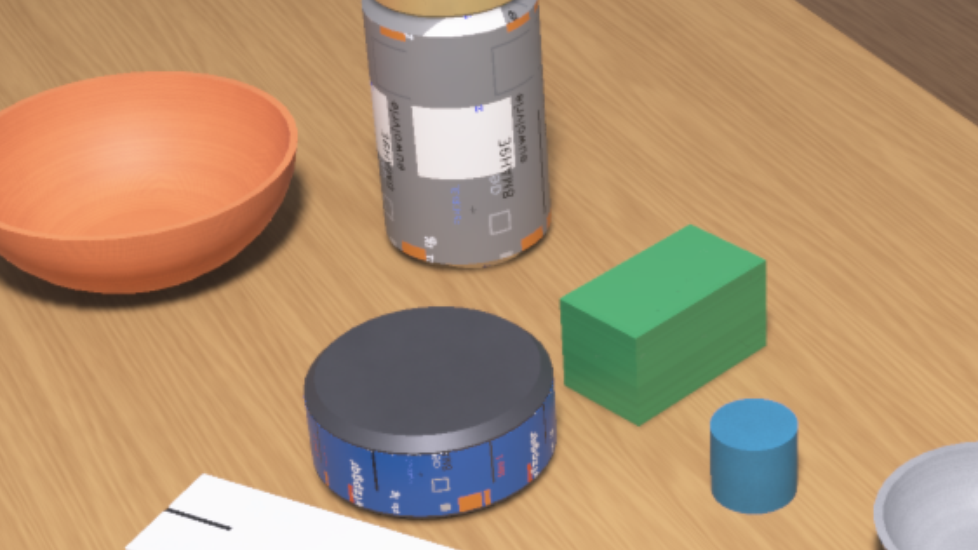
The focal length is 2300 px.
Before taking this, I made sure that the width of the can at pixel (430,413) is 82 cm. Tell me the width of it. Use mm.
It looks closer to 82 millimeters, so I'd double-check that 82 cm.

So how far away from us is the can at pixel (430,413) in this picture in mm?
around 762 millimeters

